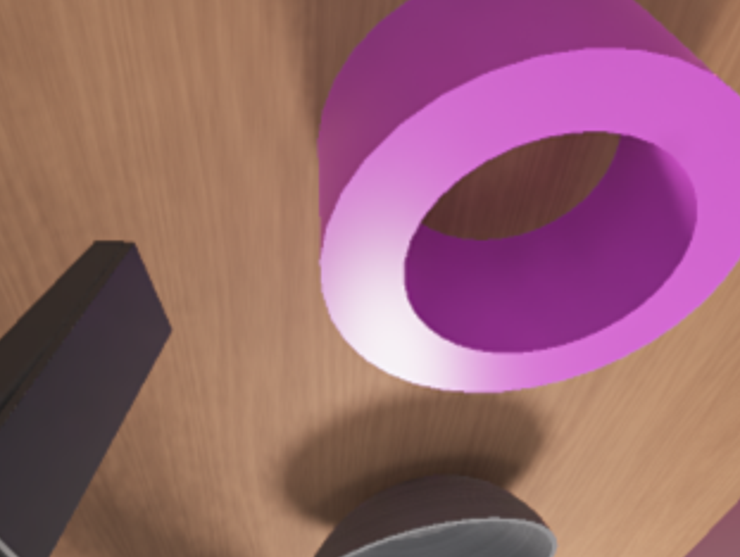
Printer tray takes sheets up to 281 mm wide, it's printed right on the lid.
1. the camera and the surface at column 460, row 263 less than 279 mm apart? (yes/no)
Yes
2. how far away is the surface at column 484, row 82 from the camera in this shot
Approximately 104 mm
